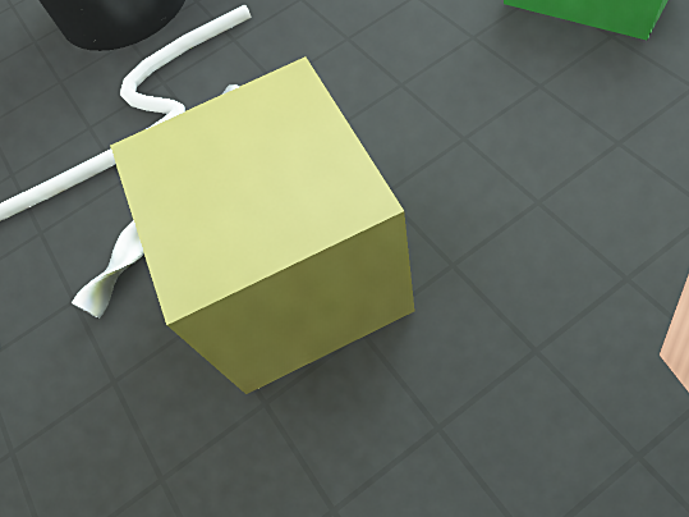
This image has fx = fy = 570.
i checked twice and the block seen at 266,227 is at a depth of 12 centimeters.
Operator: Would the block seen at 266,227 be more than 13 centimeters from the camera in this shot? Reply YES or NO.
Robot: NO.
